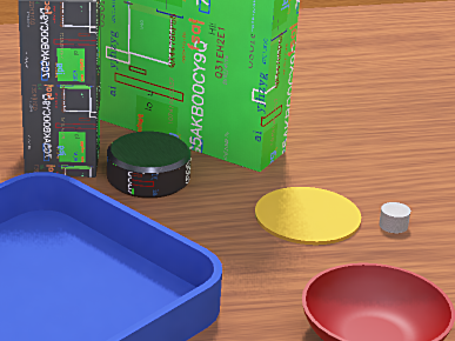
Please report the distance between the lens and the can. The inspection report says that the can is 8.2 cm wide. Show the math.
Physical span: about 8.2 cm (as stated)
Opposite edges: (107, 165), (189, 165)
Span in pixels = 189 - 107 = 82 px
Focal length: about 1200 px
Distance from the camera = focal length * physical span / span in pixels = 1200 * 8.2 / 82 = 120.0 cm
